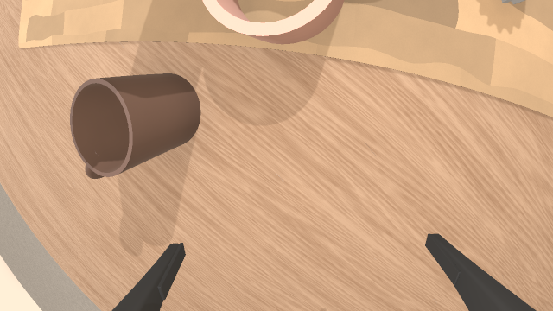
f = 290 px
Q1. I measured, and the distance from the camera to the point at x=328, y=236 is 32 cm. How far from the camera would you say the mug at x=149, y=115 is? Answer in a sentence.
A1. It's 23 cm away.

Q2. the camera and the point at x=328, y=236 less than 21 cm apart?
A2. No

